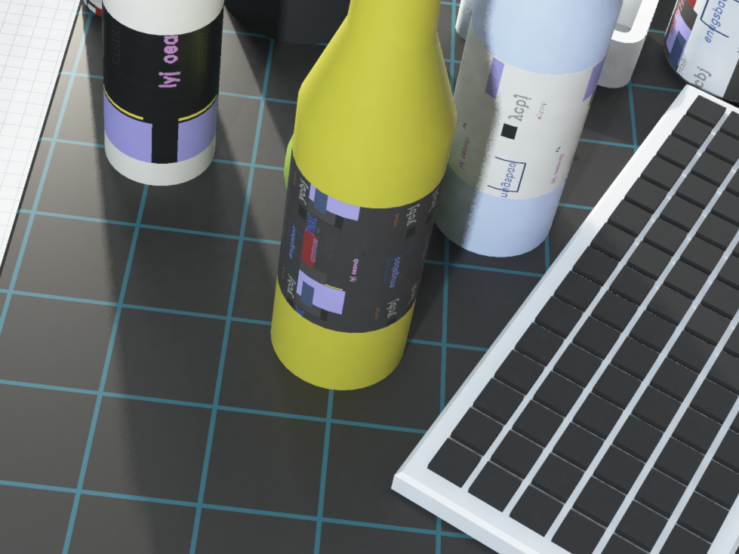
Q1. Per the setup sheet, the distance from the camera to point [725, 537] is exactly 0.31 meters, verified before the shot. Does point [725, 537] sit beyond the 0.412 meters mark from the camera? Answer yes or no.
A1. No

